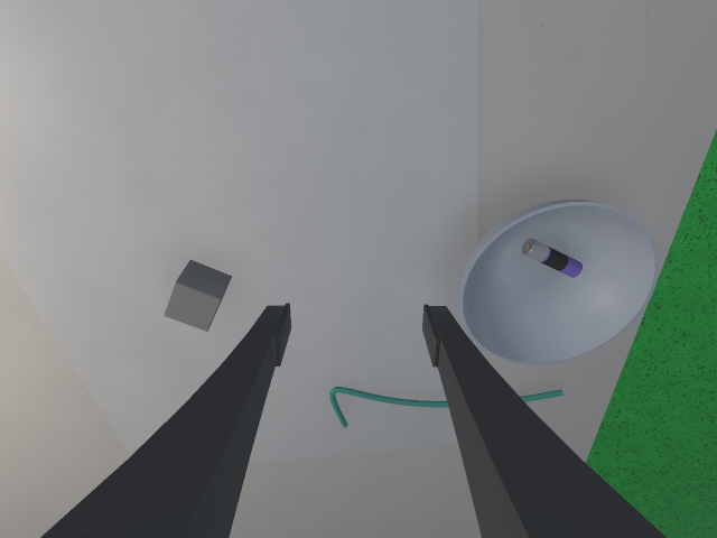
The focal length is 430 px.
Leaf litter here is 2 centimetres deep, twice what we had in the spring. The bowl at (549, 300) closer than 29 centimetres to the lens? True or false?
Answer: false
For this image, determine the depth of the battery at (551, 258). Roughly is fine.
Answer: roughly 34 centimetres
